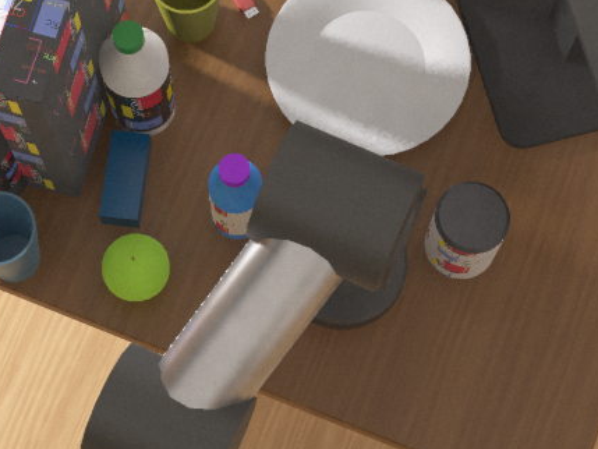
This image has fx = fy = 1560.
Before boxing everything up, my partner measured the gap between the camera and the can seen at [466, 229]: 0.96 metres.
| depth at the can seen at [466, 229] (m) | 0.96 |
